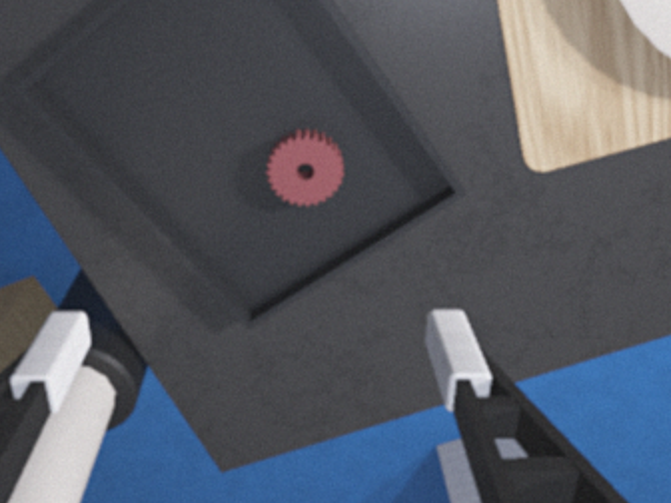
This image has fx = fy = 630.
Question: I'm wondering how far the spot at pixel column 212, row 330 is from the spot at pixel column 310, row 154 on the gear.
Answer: roughly 16.9 centimeters

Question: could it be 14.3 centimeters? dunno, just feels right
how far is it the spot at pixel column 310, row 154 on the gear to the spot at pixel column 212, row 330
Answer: roughly 16.9 centimeters

